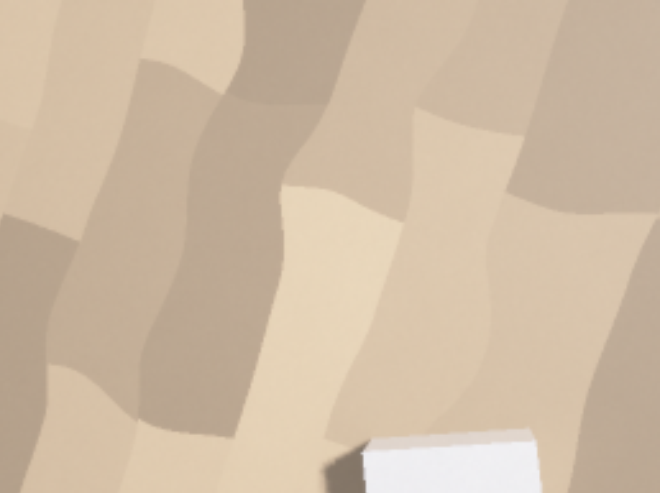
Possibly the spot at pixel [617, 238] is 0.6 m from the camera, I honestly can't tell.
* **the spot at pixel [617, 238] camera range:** 0.237 m
